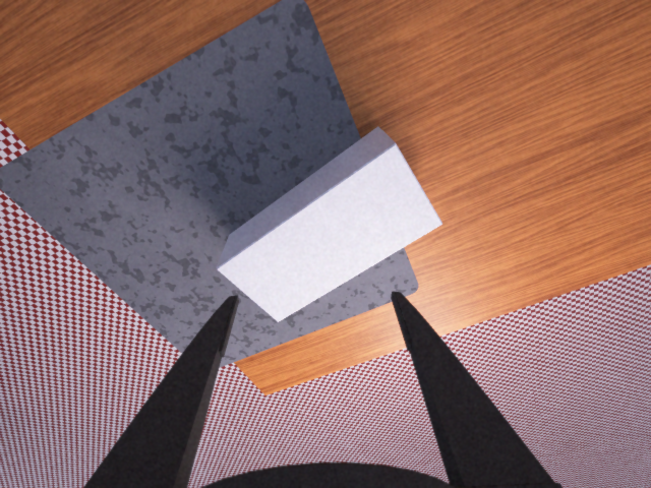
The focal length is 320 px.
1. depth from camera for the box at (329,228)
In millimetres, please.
206 mm
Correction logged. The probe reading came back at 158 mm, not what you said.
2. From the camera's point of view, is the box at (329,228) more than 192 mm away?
No
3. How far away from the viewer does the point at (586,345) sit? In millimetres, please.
1161 mm
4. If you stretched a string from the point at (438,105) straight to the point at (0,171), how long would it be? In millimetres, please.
238 mm
